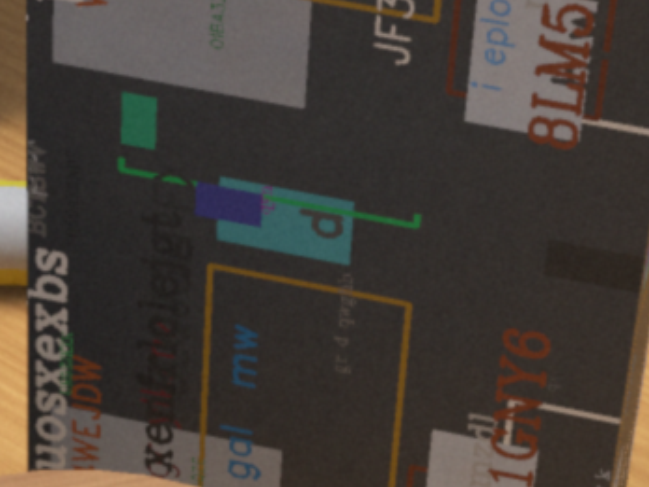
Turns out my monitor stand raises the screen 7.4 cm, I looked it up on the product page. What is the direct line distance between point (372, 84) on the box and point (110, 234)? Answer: Just about 5 cm.
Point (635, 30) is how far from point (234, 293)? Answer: They're about 7 cm apart.
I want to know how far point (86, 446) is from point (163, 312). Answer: It's about 3 cm.
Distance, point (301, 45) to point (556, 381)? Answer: Close to 6 cm.
